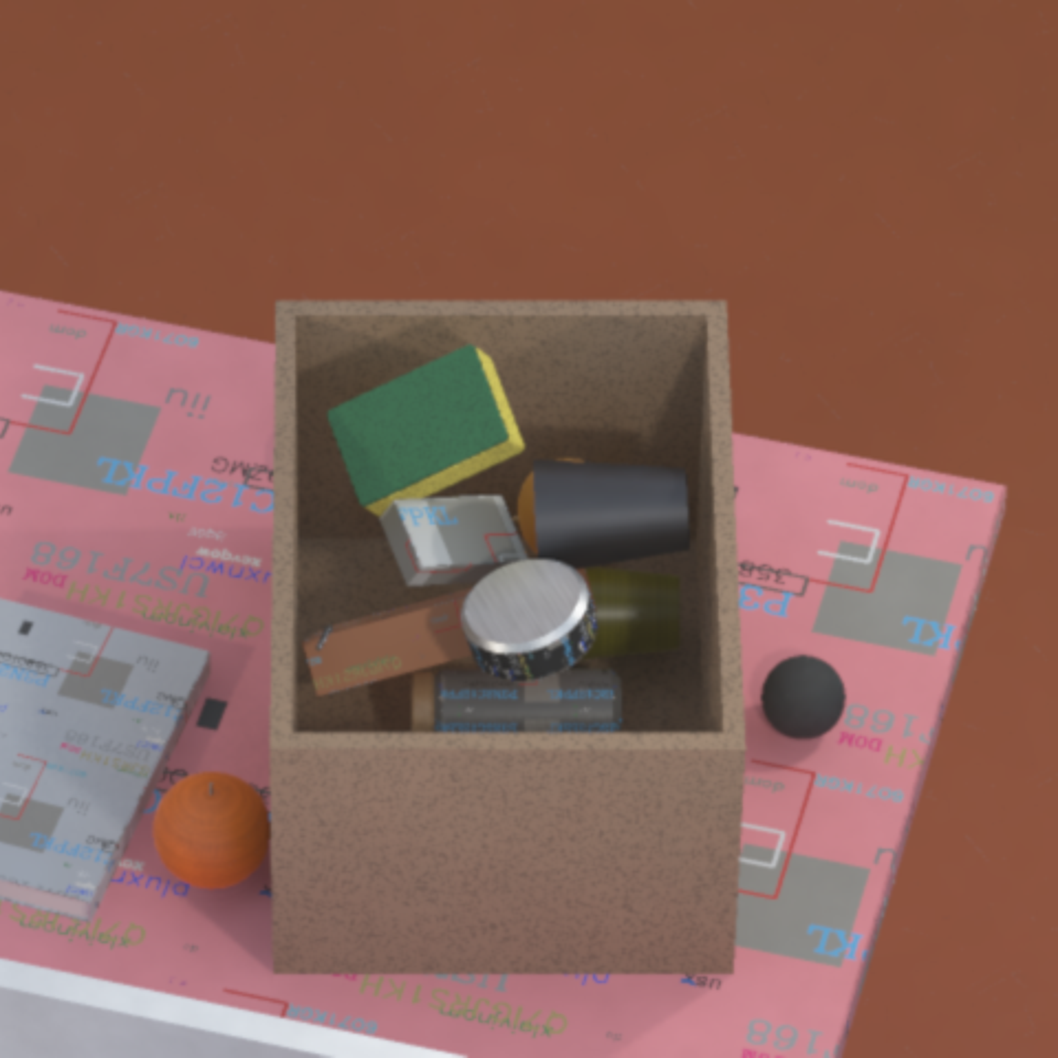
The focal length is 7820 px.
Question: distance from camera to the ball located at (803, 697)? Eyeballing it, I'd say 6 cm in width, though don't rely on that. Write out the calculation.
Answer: True span ≈ 5.6 cm
Opposite edges: (761, 697), (845, 697)
Apparent span = 845 - 761 = 84 px
Depth = focal length * true span / apparent span = 7820 * 5.6 / 84 = 521.3 cm
